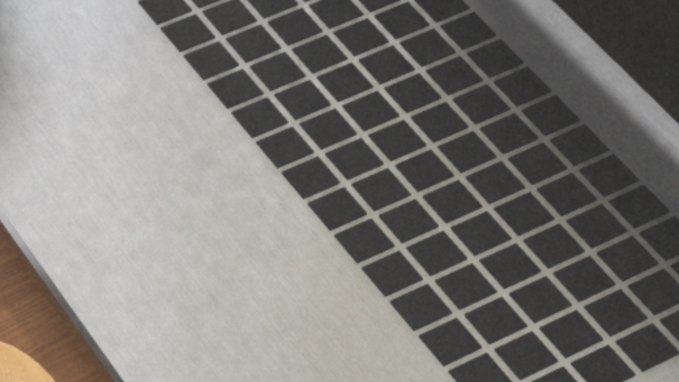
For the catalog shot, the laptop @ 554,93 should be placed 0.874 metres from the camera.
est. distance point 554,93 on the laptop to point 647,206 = 0.069 metres
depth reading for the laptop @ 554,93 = 0.971 metres
